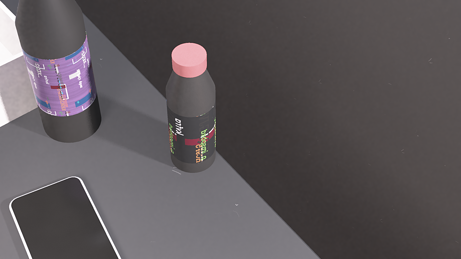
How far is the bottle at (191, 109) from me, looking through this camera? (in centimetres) Around 62.9 centimetres
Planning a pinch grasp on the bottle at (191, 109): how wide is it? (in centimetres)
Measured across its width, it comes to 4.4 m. I think there's been a mix-up: it looks like 4.4 centimetres, not 4.4 m.
